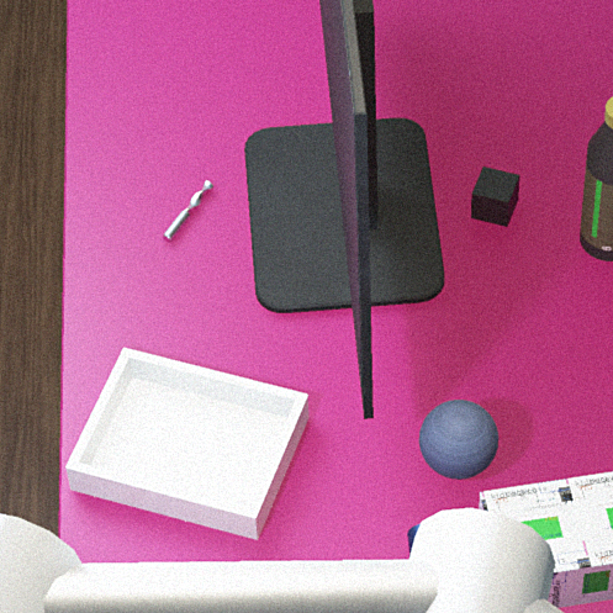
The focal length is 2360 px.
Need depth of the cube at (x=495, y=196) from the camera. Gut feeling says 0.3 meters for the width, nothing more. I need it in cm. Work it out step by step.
Real size ≈ 4.1 cm
Edge pixels: (472, 190), (516, 201)
Size in pixels = √((516 − 472)² + (201 − 190)²) = 45 px
Depth = focal length × real size / size in pixels = 2360 × 4.1 / 45 = 215.0 cm
